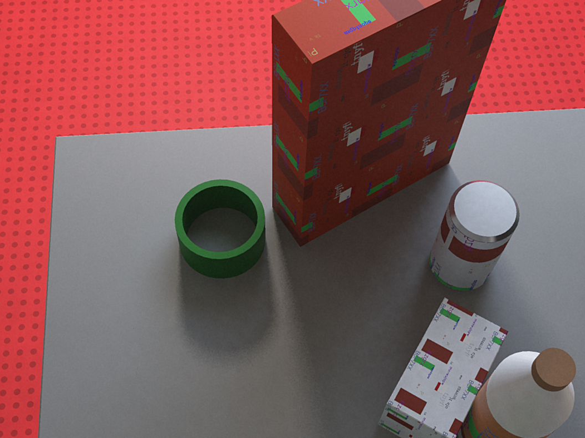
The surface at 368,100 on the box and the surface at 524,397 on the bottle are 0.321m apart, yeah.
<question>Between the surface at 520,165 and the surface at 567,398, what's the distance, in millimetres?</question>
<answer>418 mm.</answer>
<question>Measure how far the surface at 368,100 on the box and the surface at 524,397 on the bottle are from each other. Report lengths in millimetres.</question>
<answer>321 mm.</answer>
